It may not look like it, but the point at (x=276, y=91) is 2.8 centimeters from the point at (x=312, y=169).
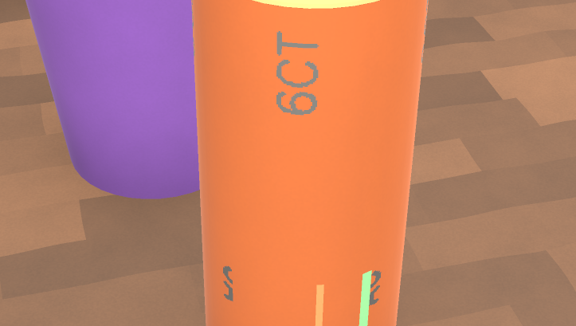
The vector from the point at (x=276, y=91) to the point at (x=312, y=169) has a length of 2.8 centimeters.
